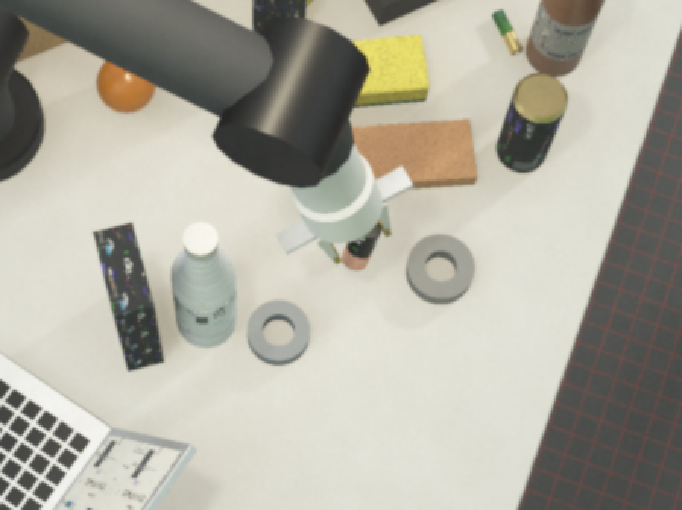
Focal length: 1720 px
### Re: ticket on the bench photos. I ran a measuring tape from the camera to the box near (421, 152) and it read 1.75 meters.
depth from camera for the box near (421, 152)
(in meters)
1.75 meters.

